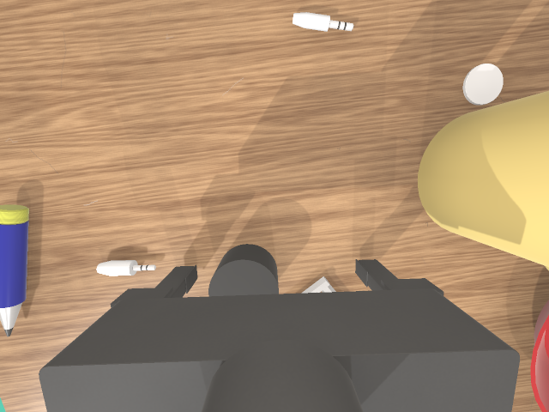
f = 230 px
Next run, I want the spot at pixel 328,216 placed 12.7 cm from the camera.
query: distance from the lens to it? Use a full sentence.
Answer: The spot at pixel 328,216 has a depth from the camera of 15.2 cm.
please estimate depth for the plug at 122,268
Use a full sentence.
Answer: In camera coordinates, the plug at 122,268 has a depth of 14.6 cm.
